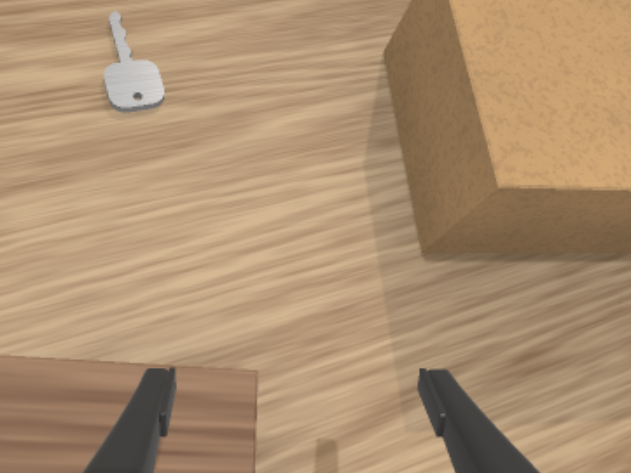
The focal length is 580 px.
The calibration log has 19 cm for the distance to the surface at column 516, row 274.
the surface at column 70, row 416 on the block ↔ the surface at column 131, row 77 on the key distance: 10.9 cm
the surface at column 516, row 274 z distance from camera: 19 cm
